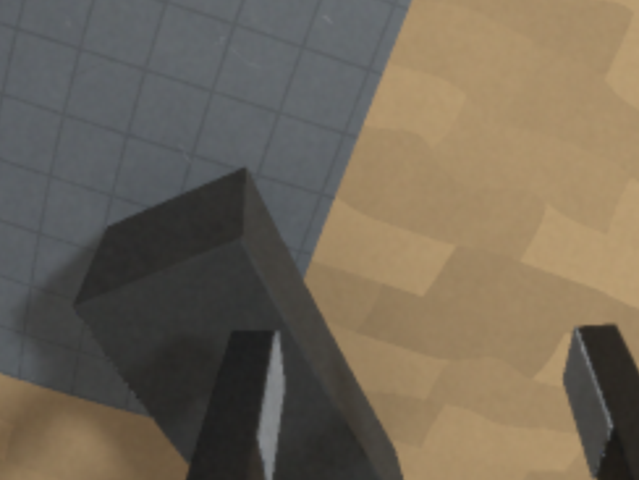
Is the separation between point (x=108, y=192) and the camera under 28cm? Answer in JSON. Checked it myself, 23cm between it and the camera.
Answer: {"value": true}
